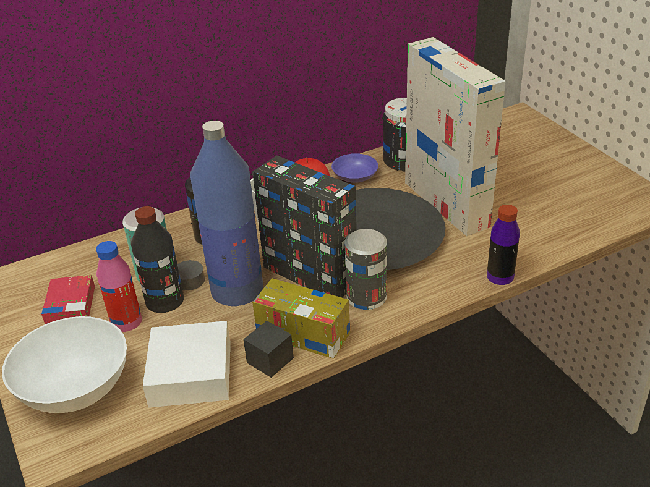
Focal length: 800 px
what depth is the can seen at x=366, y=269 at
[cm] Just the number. 123.4
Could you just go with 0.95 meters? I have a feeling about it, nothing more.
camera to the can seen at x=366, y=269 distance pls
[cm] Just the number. 123.4
